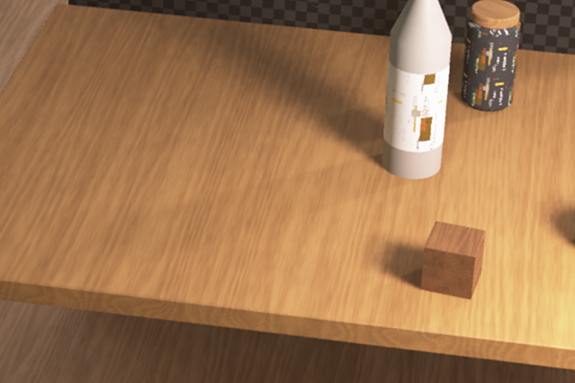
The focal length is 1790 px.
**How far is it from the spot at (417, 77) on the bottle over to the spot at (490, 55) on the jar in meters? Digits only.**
0.22

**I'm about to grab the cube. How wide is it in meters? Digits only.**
0.07

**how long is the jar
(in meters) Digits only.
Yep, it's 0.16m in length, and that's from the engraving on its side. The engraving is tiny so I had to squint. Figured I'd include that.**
0.16

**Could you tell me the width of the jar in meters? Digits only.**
0.07

